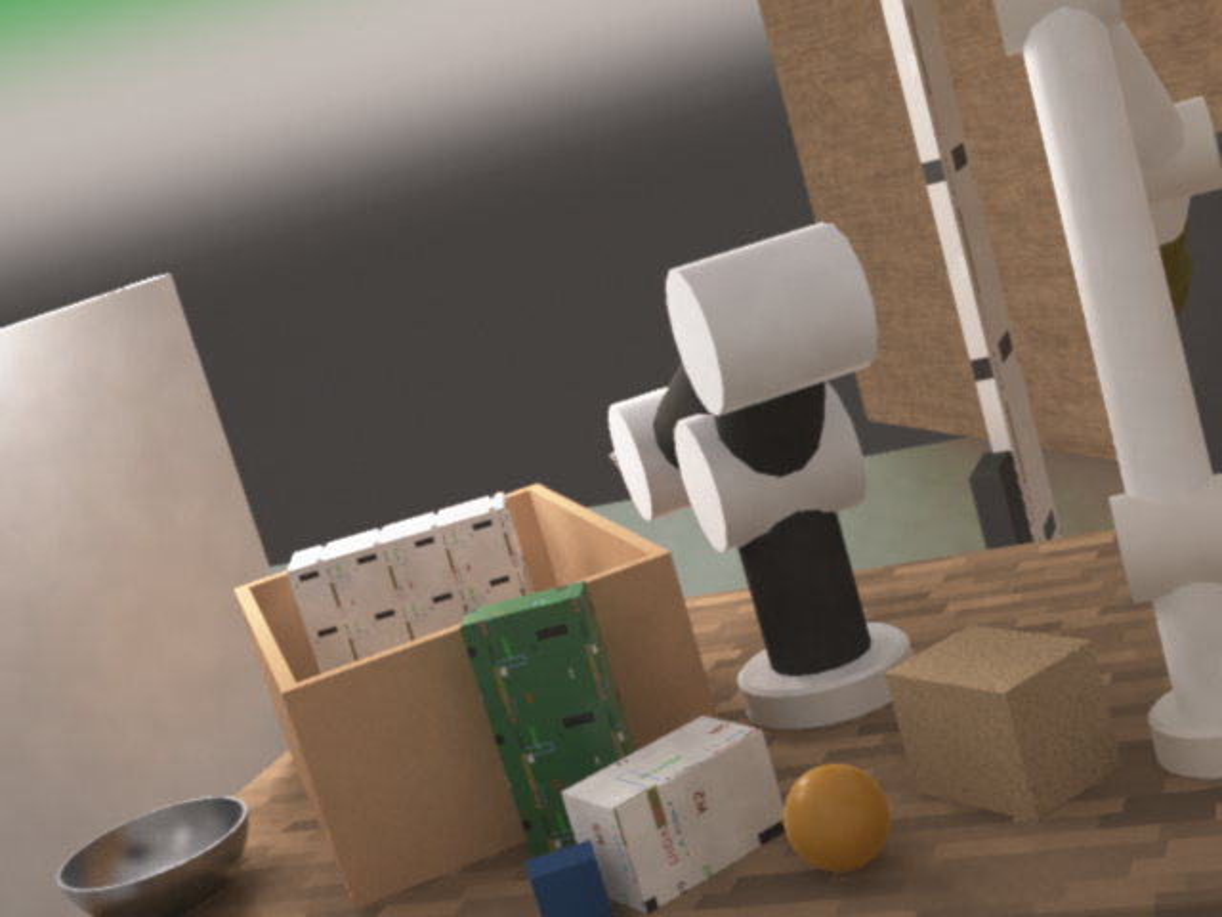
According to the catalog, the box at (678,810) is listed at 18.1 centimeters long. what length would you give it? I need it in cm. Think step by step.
True size = 18.1 cm, as given
There's nothing to calculate: the length is 18.1 cm.
